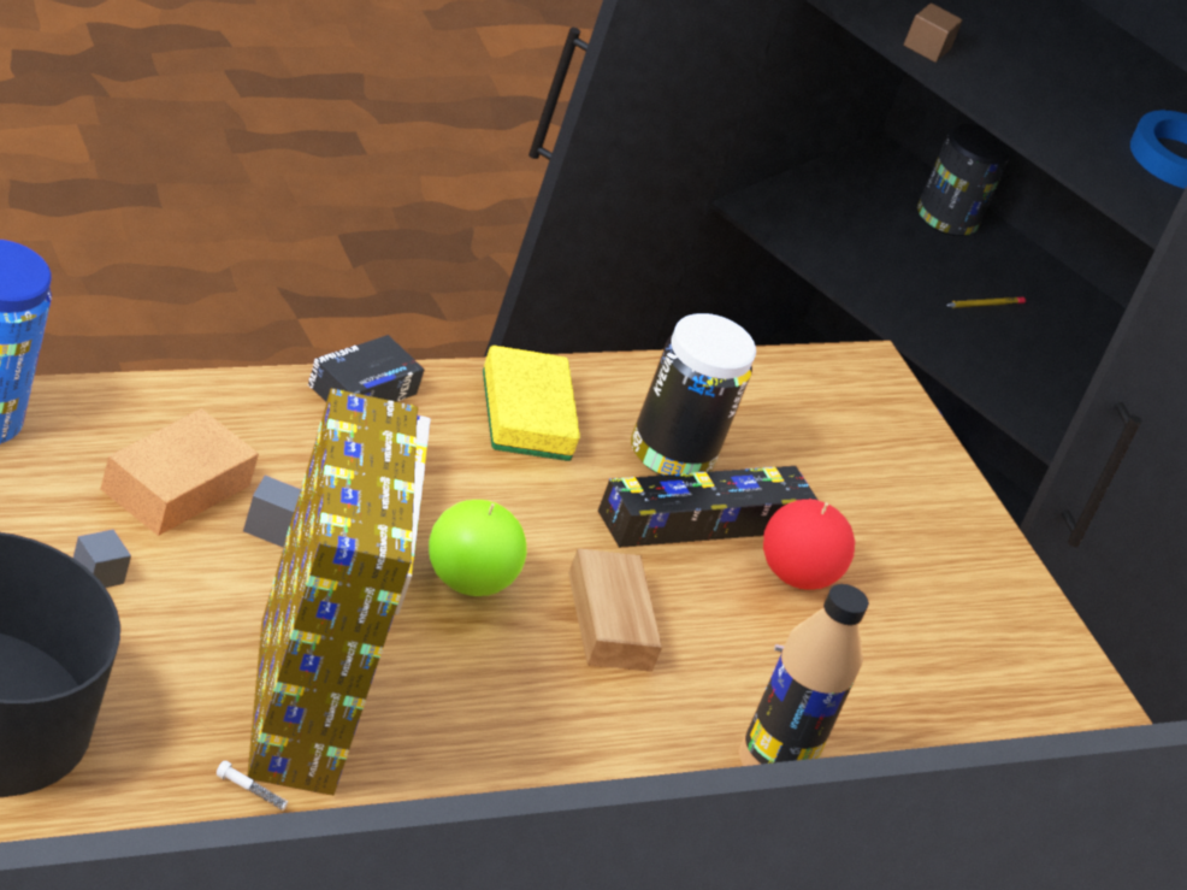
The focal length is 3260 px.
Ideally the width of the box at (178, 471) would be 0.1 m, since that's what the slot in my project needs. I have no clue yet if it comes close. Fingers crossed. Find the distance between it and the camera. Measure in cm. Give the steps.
Physical size ≈ 7.1 cm
Edges: (157, 432), (201, 511)
Apparent size = √((201 − 157)² + (511 − 432)²) = 90 px
Distance from the camera = focal length × physical size / apparent size = 3260 × 7.1 / 90 = 257.2 cm
